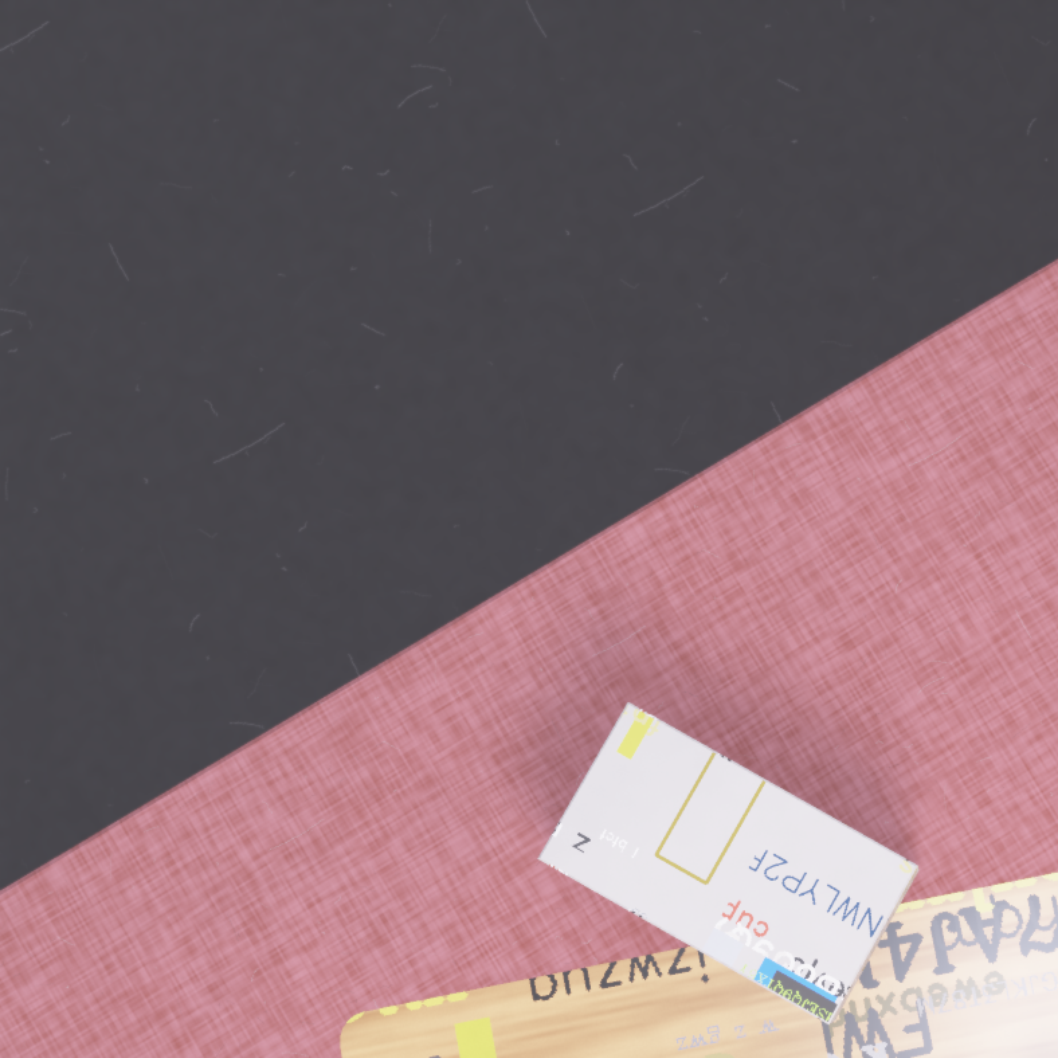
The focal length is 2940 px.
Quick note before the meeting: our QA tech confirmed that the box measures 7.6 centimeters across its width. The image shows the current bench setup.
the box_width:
7.6 centimeters
